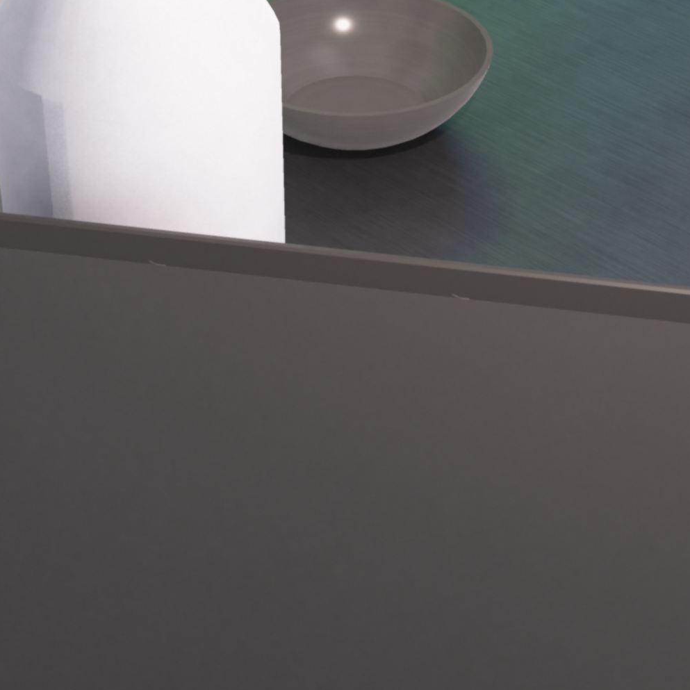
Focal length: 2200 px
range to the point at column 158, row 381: 62.5 centimetres
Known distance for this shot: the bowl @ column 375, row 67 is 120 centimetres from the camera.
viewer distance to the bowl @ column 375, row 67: 120 centimetres
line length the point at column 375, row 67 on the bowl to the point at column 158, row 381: 55.3 centimetres
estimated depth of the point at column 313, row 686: 68.6 centimetres
